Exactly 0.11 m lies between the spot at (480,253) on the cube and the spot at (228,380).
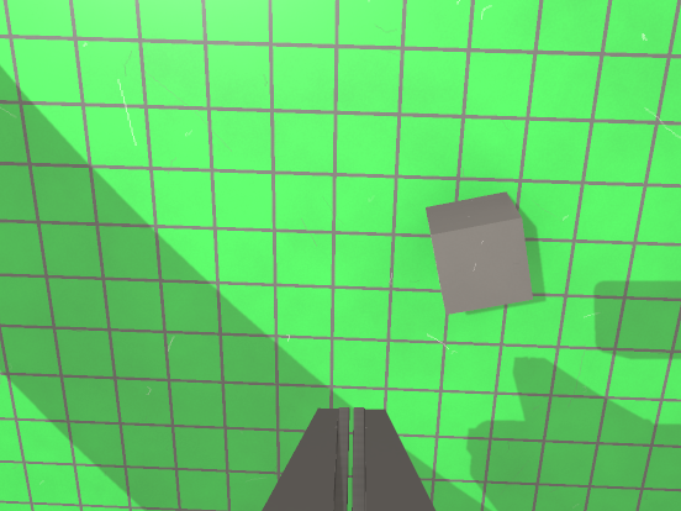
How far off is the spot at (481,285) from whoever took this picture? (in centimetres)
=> 21.2 cm
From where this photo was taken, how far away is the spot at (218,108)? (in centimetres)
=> 22.3 cm
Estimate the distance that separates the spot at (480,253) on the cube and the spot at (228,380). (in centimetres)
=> 11 cm
